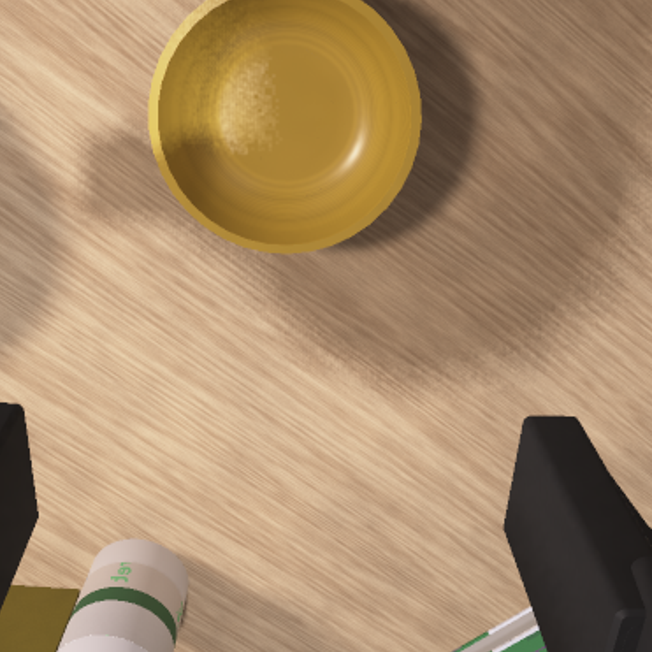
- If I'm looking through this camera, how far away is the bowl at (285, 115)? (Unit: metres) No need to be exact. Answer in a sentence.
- It's 0.27 m away.
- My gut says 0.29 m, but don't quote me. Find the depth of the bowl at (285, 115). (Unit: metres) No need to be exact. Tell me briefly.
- 0.27 m, roughly.
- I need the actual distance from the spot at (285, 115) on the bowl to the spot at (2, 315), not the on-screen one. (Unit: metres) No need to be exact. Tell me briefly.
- Around 0.13 m.
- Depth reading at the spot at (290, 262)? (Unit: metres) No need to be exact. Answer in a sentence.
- I'd say 0.29 m.
